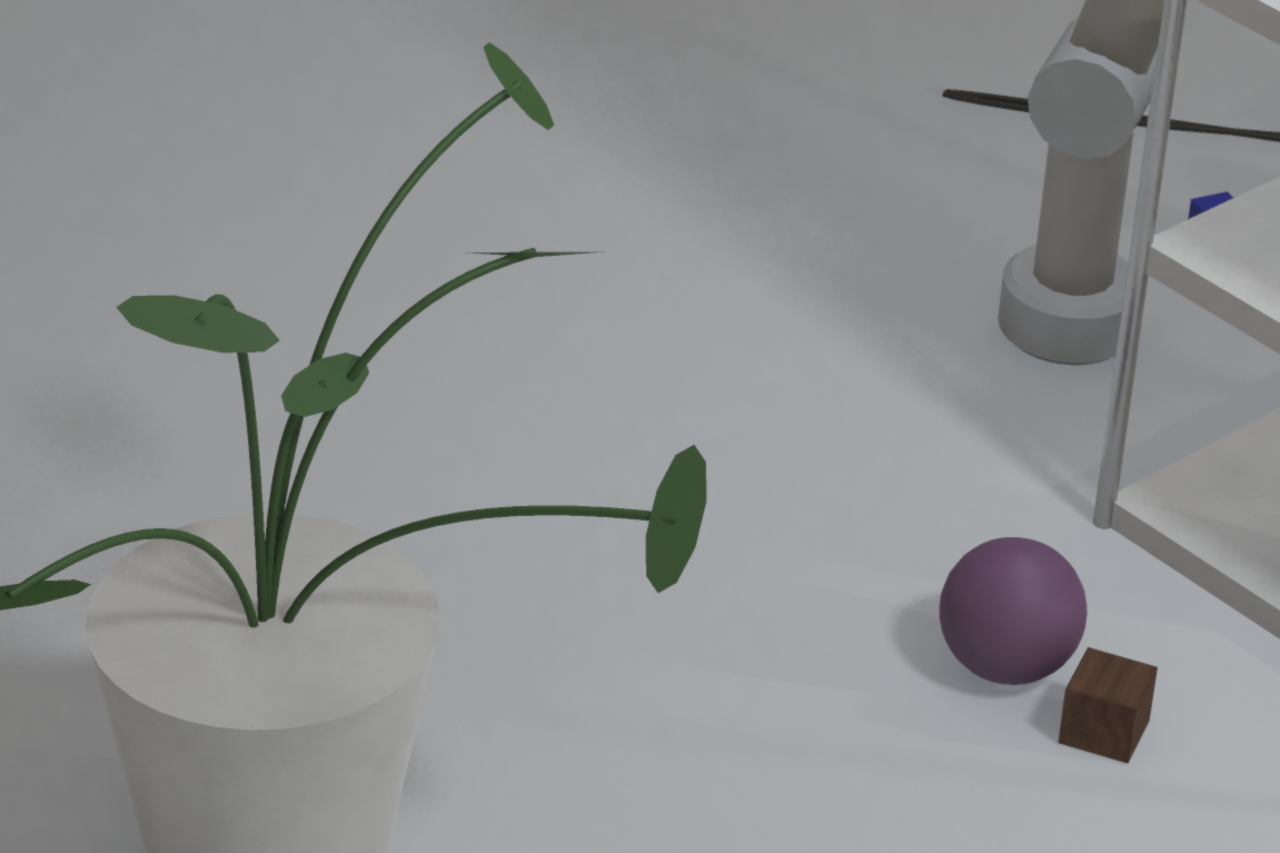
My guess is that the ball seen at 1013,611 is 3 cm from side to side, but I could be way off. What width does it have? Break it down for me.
Depth ≈ 170.4 cm
Edge pixels: (940, 611), (1087, 611)
Span in pixels = 1087 - 940 = 147 px
Focal length ≈ 3820 px
Real span = depth * span in pixels / focal length = 170.4 * 147 / 3820 = 6.6 cm
